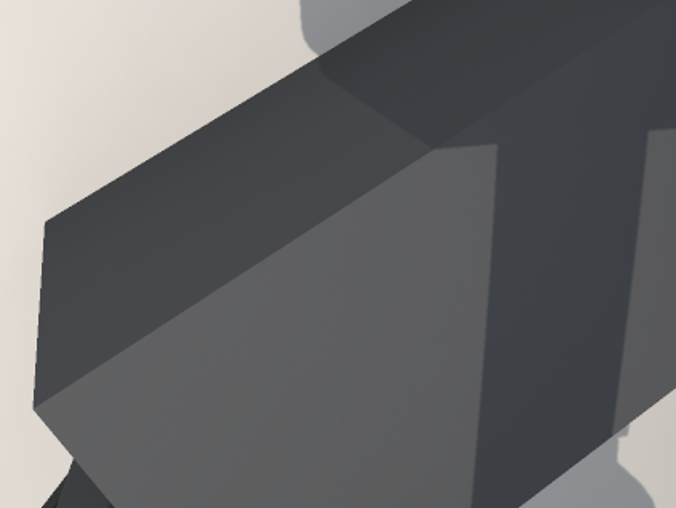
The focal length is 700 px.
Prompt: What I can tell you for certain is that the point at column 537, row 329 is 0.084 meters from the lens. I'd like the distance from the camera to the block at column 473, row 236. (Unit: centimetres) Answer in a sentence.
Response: That's 7.7 centimetres.

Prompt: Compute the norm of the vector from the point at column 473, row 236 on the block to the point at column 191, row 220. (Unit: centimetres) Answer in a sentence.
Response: I get 3.5 centimetres.

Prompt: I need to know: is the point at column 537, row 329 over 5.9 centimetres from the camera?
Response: Yep.

